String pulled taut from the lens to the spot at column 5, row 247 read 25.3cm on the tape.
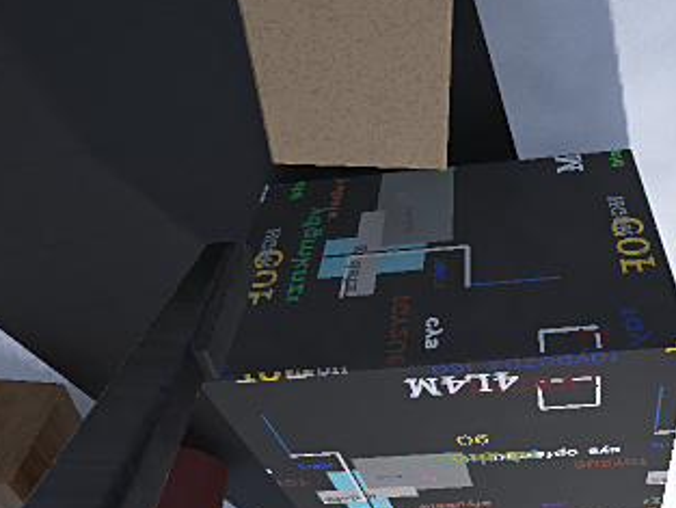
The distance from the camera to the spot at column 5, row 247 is 25.3cm.
